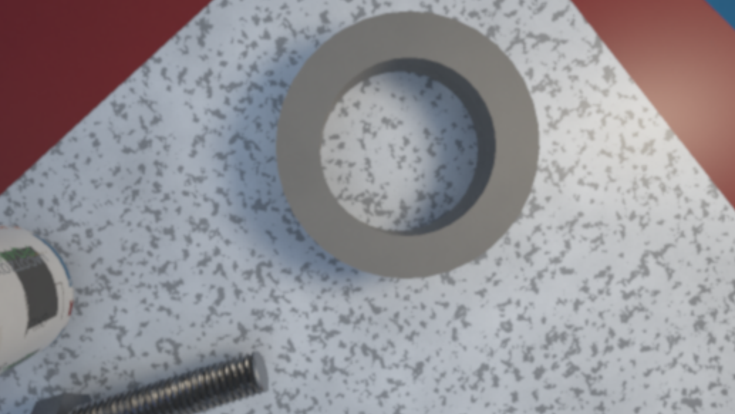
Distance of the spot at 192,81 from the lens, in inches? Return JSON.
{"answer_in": 8.1}
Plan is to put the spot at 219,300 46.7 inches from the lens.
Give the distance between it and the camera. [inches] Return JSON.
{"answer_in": 8.4}
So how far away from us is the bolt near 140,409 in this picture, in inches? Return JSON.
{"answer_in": 7.4}
